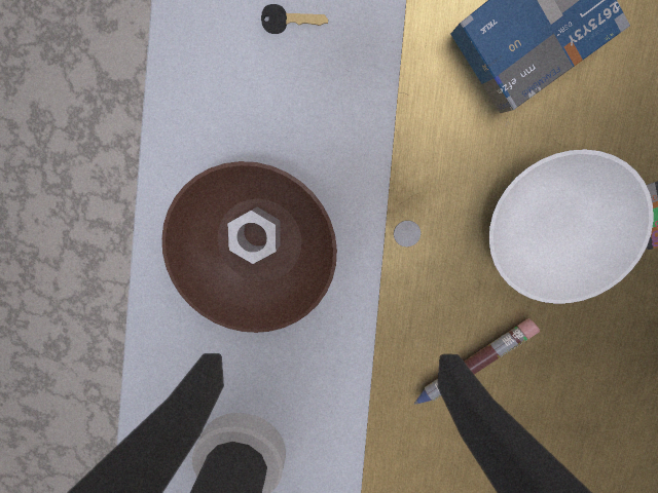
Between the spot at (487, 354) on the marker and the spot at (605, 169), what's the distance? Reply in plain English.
That's roughly 172 millimetres.
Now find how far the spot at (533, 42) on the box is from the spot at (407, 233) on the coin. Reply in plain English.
It comes to 158 millimetres.
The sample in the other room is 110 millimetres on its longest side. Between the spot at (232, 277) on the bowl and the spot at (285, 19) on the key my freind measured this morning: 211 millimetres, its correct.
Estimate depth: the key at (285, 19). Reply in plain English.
Depth: 276 millimetres.
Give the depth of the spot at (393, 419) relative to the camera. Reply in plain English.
That's 359 millimetres.
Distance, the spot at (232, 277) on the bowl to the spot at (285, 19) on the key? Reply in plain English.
The answer is 211 millimetres.
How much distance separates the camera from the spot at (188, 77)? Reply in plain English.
293 millimetres.
